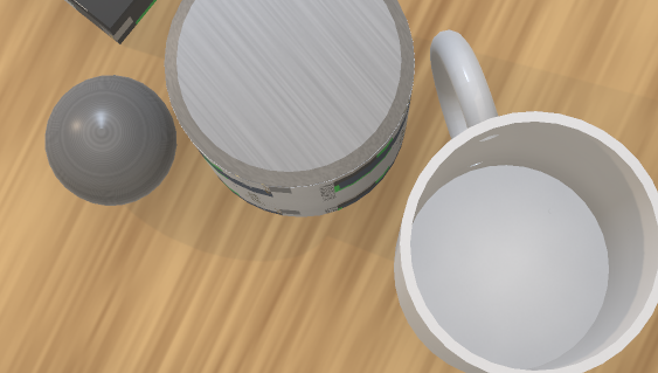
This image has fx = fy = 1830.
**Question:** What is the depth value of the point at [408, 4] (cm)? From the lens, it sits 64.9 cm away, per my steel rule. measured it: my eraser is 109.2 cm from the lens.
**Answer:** 64.9 cm.

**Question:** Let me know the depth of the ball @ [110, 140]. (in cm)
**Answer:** 60.2 cm.

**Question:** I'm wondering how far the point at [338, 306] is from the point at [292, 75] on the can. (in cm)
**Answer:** 12.8 cm.

